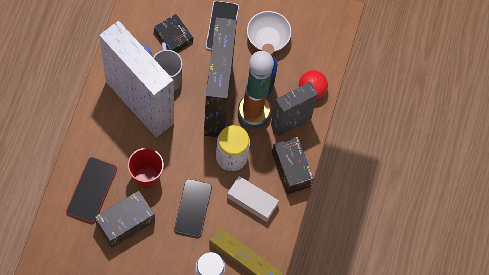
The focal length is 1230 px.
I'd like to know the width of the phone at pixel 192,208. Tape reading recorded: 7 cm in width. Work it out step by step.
True size = 7.0 cm (as stated)
Answer: 7.0 cm
